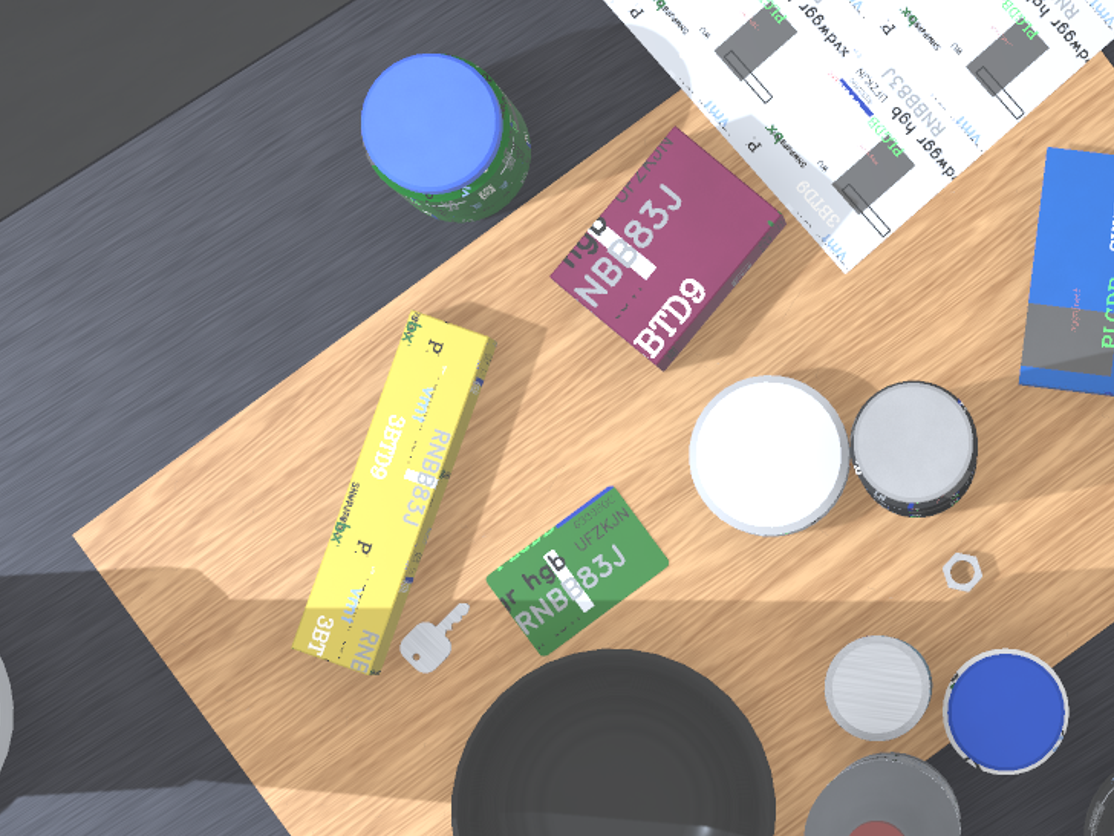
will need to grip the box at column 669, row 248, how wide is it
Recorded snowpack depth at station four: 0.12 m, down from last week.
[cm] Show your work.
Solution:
Distance from the camera ≈ 182.9 cm
Edge pixels: (607, 323), (731, 174)
Span in the image = √((731 - 607)² + (323 - 174)²) = 194 px
Focal length ≈ 3460 px
Actual span = distance from the camera × span in the image / focal length = 182.9 × 194 / 3460 = 10.3 cm
